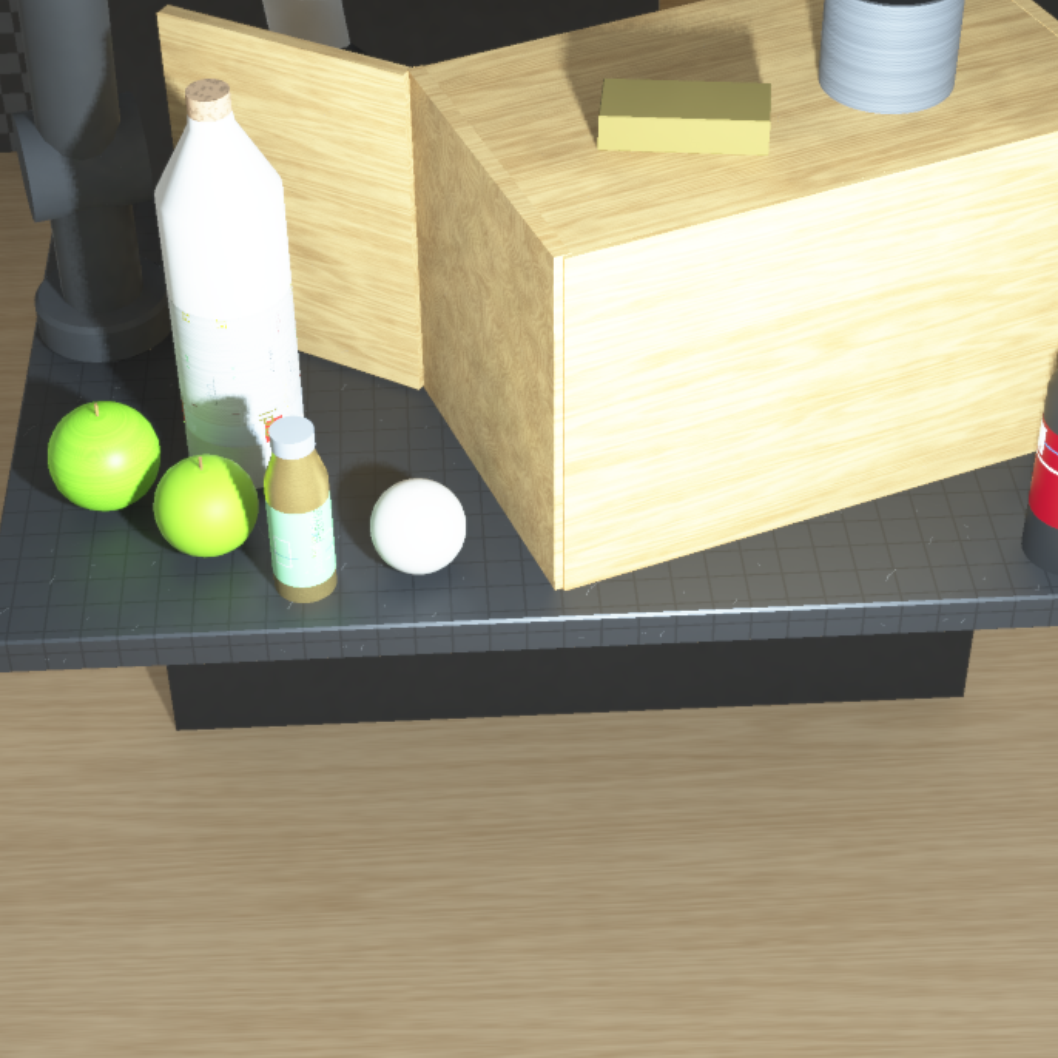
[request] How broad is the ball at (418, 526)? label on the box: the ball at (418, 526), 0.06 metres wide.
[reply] 0.06 metres
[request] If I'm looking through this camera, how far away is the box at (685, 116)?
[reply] The camera is 1.38 metres from the box at (685, 116).
